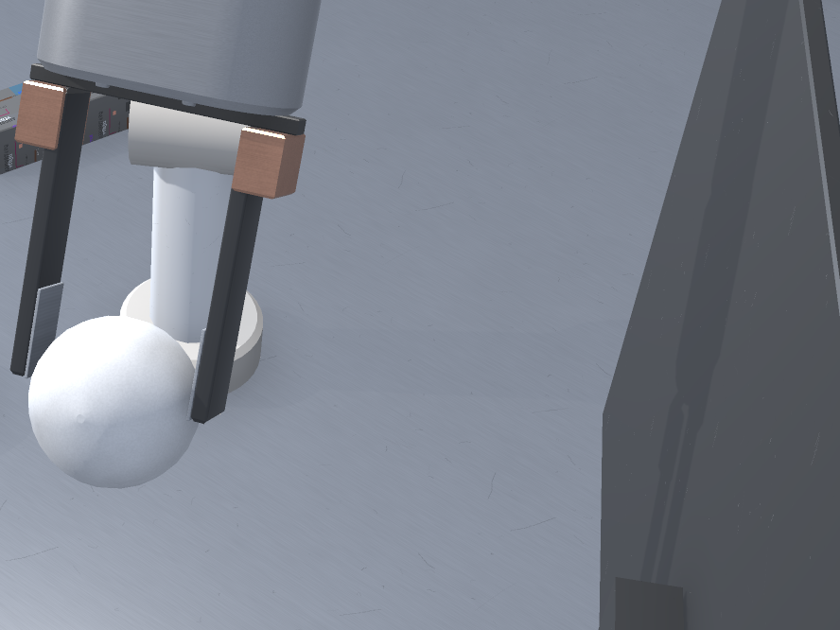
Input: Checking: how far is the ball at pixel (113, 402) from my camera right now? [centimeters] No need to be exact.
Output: 65
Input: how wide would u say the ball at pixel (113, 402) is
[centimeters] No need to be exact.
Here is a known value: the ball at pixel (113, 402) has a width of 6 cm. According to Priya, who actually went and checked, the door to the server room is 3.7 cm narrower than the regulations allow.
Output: 6
